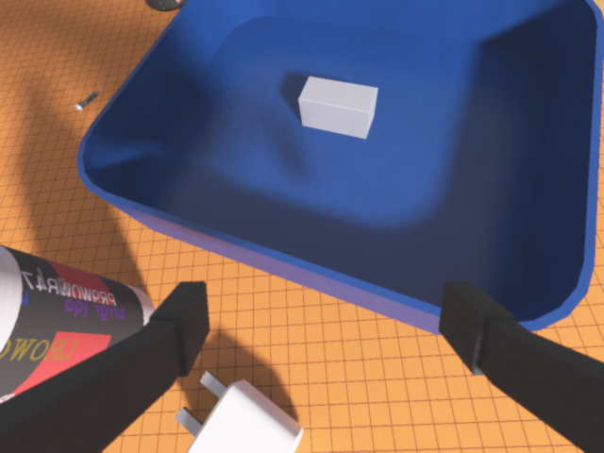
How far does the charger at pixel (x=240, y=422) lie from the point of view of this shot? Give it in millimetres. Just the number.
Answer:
151
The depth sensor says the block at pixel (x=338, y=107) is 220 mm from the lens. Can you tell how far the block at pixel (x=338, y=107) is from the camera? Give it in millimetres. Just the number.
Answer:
220
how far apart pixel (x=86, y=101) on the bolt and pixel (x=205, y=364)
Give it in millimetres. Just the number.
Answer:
283
